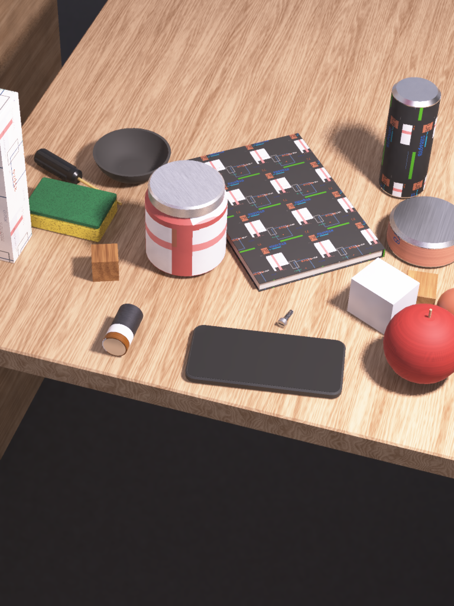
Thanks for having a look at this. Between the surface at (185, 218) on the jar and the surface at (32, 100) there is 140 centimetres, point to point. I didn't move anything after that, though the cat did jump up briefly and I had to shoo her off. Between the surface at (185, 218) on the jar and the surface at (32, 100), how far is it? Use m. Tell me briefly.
Straight line: 1.4 metres.
